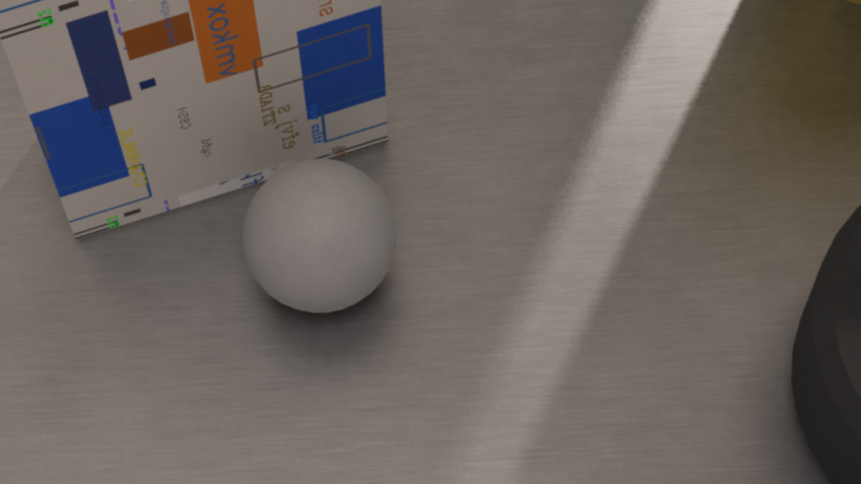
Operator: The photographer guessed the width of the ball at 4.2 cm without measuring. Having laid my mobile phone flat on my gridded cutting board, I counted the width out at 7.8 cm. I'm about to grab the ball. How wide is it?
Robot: 3.9 cm or so.
